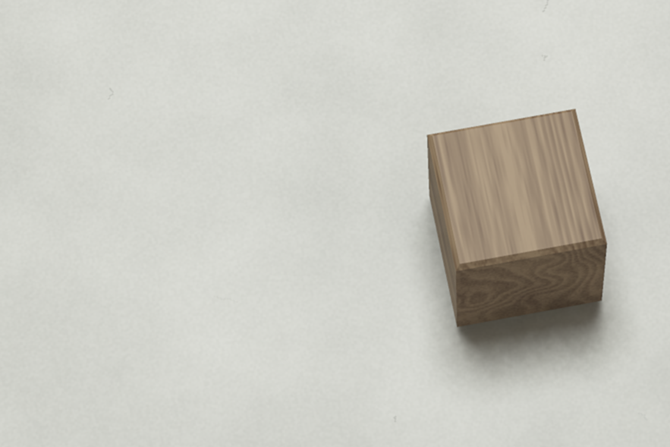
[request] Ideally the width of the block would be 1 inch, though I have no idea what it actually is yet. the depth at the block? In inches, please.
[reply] 22.9
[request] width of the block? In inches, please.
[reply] 1.3
